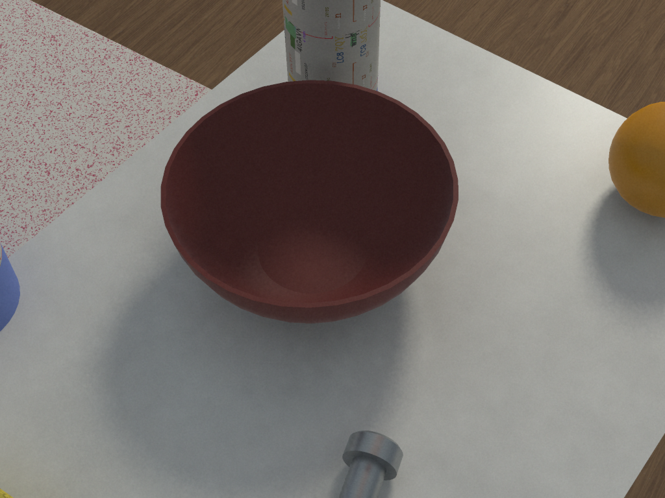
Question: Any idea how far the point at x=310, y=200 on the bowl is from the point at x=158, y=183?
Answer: approximately 107 mm

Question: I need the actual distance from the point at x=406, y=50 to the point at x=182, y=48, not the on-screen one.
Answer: approximately 1146 mm

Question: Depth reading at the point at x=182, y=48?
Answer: approximately 1814 mm

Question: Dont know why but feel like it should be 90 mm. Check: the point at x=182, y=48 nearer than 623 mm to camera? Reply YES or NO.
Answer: NO

